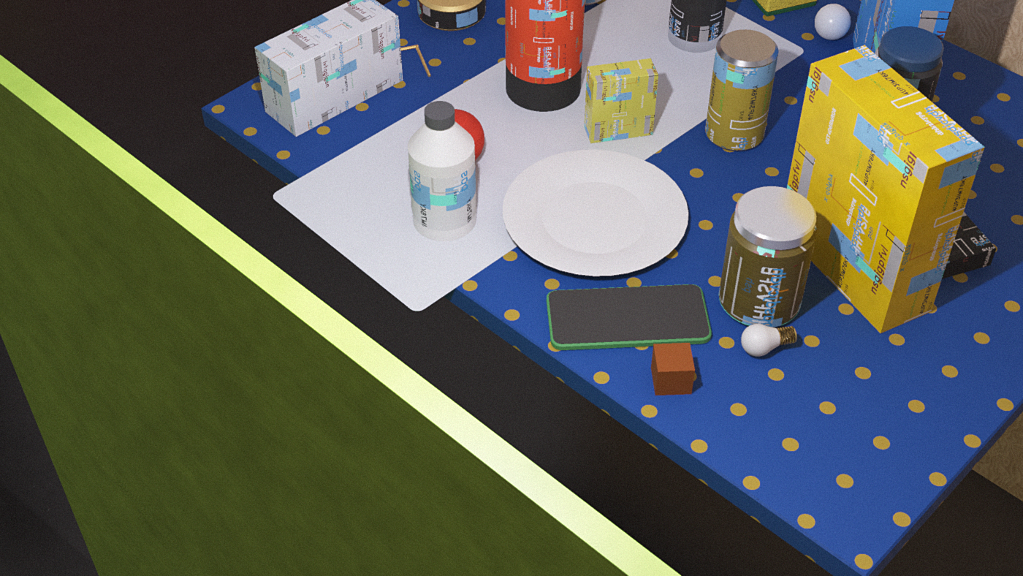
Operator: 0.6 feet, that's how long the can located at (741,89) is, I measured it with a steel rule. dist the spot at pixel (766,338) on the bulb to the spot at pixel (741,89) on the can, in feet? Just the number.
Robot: 1.4
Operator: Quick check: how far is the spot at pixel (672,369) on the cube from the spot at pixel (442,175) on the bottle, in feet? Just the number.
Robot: 1.4
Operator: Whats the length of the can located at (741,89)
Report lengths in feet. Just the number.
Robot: 0.6
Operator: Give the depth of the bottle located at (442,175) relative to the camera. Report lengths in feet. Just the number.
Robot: 6.1
